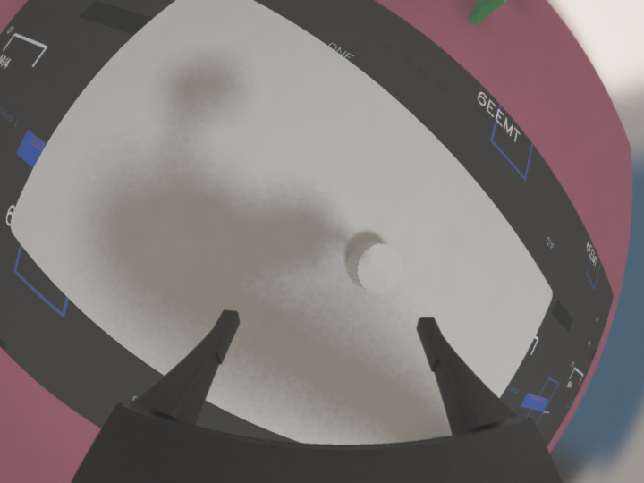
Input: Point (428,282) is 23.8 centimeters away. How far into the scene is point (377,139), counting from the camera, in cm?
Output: 22
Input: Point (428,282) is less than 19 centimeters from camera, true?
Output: Nope
